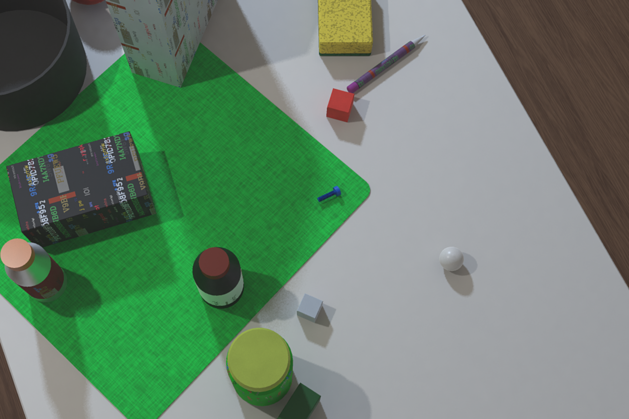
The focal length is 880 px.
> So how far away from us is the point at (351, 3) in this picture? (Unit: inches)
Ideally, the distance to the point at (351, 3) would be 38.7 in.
41.9 in
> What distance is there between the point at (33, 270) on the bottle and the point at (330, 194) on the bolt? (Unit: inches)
13.2 in
